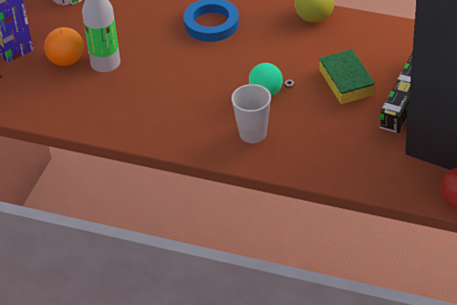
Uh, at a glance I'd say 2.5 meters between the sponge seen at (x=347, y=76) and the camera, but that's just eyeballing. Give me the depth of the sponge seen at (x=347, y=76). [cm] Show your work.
Physical span ≈ 8.0 cm
Edges: (330, 86), (363, 66)
Span in pixels = √((363 − 330)² + (86 − 66)²) = 39 px
Focal length ≈ 1210 px
Distance from the camera = focal length × physical span ÷ span in pixels = 1210 × 8.0 ÷ 39 = 248.2 cm
